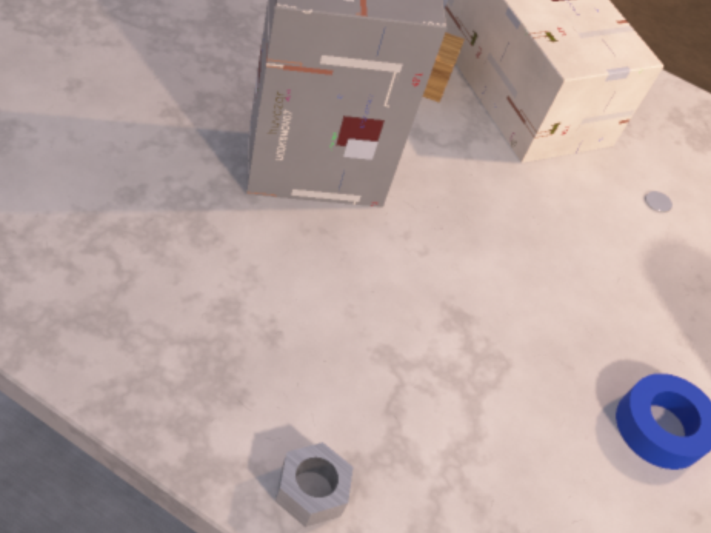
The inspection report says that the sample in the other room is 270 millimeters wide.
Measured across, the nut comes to 38 millimeters.
